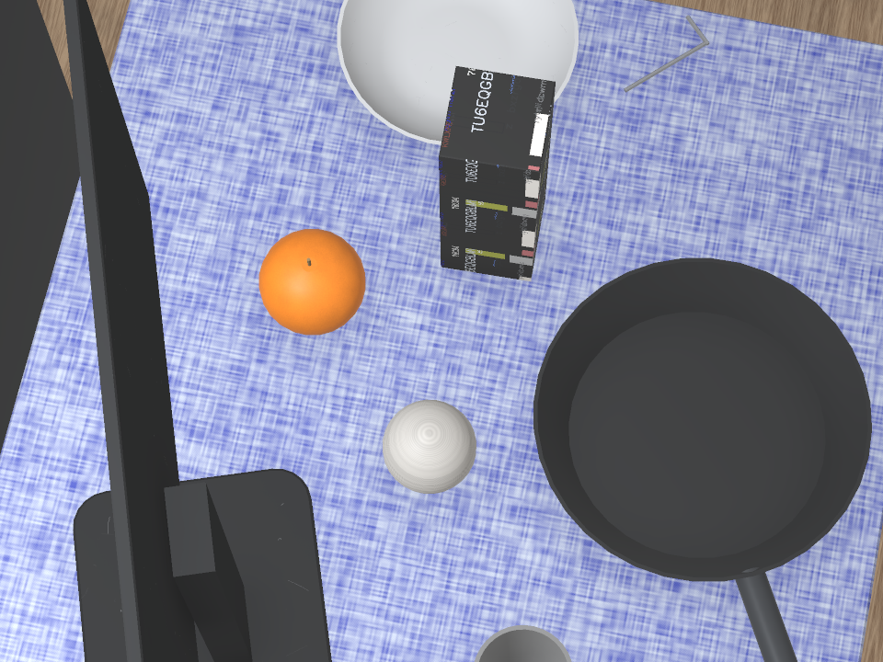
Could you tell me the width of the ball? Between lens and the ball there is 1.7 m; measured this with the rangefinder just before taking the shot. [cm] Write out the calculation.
Depth ≈ 170.0 cm (given)
Endpoints: (383, 446), (475, 446)
Size in the image = 475 − 383 = 92 px
Focal length ≈ 2400 px
Physical size = depth × size in the image / focal length = 170.0 × 92 / 2400 = 6.5 cm
